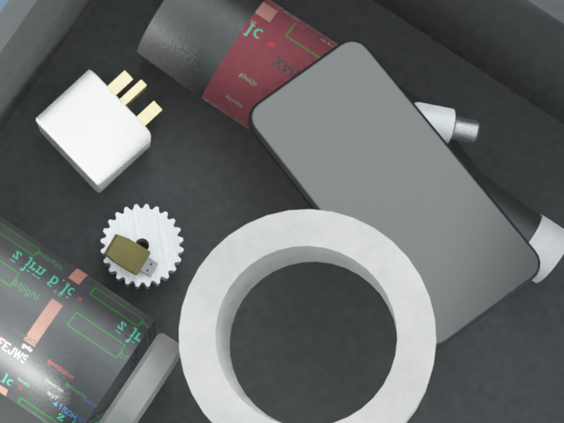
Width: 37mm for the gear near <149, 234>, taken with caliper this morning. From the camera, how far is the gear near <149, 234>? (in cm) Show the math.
Physical span = 3.7 cm (your figure)
Edge pixels: (108, 228), (175, 264)
Span in pixels = sqrt((175 - 108)**2 + (264 - 228)**2) = 76 px
Focal length ~ 1370 px
Distance = focal length * physical span / span in pixels = 1370 * 3.7 / 76 = 66.7 cm
